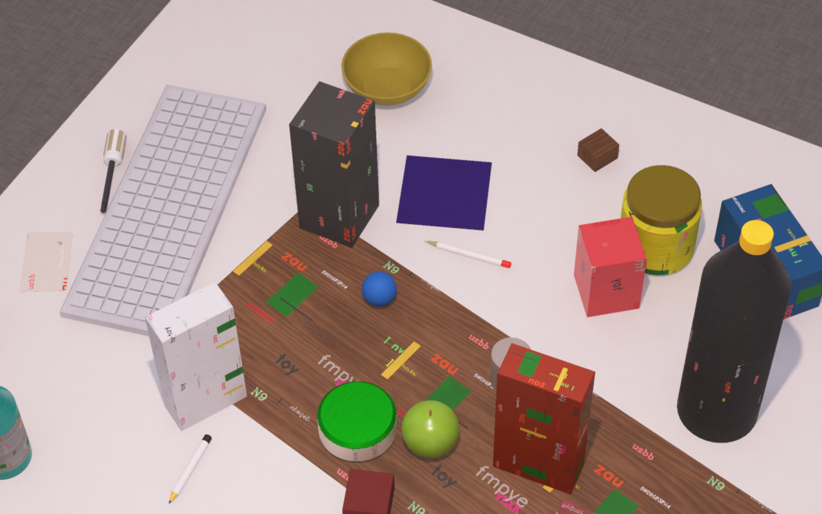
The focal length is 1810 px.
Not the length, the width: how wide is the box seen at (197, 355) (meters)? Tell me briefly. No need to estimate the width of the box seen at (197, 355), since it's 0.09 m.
0.09 m
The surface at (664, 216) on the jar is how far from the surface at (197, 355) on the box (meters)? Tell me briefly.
Straight line: 0.54 m.
